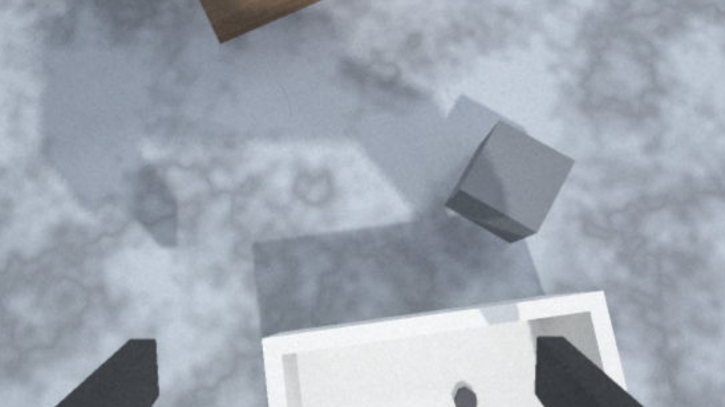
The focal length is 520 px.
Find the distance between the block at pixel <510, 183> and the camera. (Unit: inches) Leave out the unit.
7
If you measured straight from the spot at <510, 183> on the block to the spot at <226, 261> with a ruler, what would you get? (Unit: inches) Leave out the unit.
4
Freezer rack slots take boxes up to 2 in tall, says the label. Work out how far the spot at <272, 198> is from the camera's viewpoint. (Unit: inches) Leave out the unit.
8
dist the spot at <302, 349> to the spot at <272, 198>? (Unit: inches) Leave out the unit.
3
